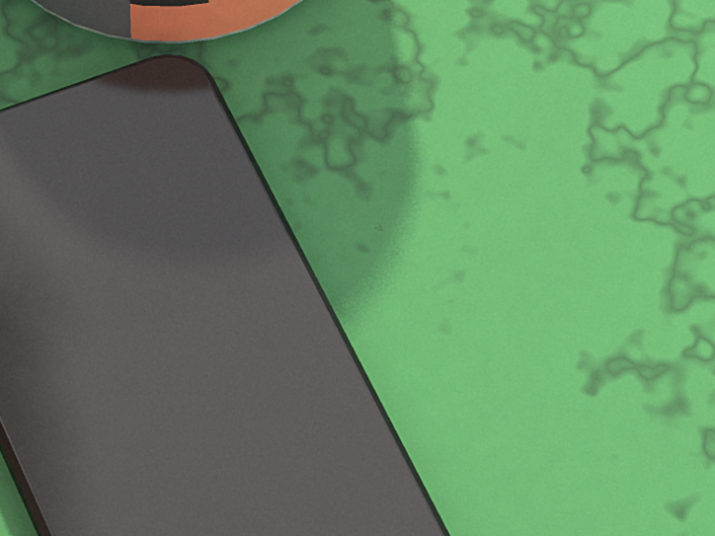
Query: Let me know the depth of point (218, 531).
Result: 58.6 cm
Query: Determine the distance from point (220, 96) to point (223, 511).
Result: 9.5 cm
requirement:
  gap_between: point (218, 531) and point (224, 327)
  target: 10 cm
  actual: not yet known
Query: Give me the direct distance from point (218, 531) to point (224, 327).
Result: 4.4 cm
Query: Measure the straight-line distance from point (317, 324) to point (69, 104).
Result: 7.2 cm
